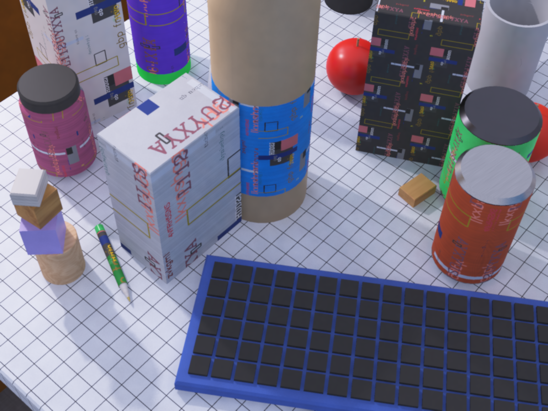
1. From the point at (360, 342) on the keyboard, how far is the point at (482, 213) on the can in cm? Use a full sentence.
A straight line from the point at (360, 342) on the keyboard to the point at (482, 213) on the can would be 14.7 centimeters long.
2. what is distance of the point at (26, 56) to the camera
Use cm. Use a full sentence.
Seen from the camera, the point at (26, 56) lies at a depth of 113.4 centimeters.
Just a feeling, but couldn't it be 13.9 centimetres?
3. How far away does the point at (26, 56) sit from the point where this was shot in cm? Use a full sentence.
Along the camera's viewing axis, the point at (26, 56) is 113.4 centimeters out.
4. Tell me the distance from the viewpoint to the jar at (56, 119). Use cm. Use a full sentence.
Measured from the camera, the jar at (56, 119) is 74.4 centimeters away.
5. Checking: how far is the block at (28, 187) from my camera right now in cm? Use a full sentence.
The z-distance from the camera to the block at (28, 187) is 64.5 centimeters.
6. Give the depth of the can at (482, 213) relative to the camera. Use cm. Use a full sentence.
The z-distance from the camera to the can at (482, 213) is 65.9 centimeters.
